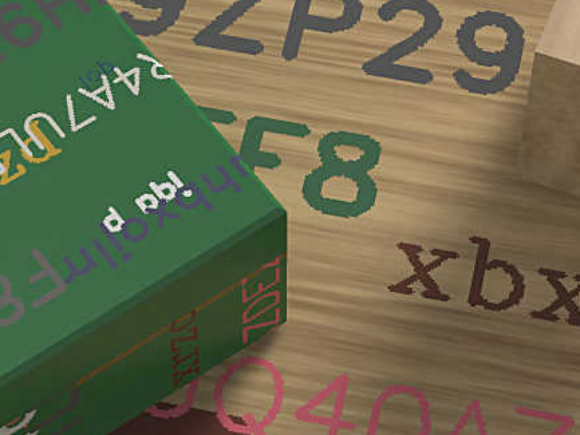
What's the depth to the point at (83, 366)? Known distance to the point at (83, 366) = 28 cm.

The point at (83, 366) has a depth from the camera of 28 cm.

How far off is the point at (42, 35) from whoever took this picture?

The z-distance from the camera to the point at (42, 35) is 30 cm.

